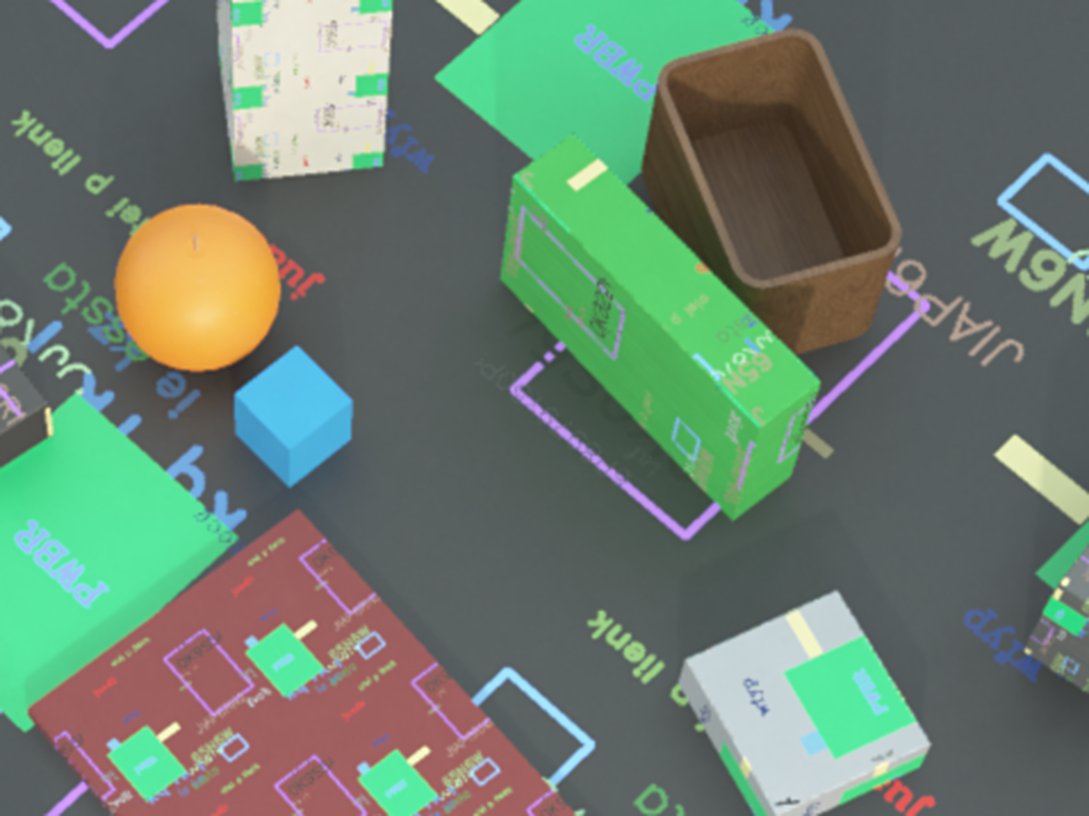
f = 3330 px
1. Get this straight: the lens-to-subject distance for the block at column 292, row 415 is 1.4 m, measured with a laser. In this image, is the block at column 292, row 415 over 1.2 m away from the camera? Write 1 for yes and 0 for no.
1
